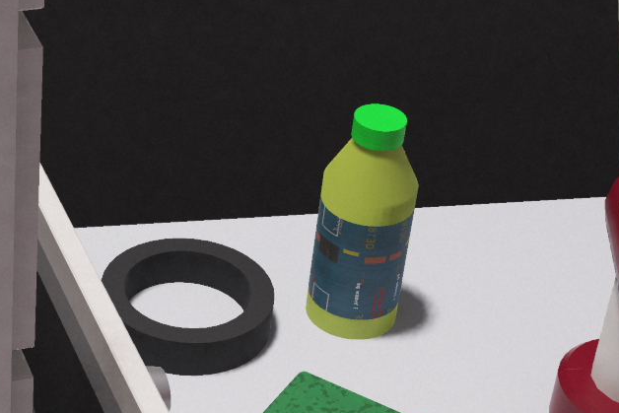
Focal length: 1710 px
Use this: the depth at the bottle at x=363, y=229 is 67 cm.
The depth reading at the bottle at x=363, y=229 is 67 cm.
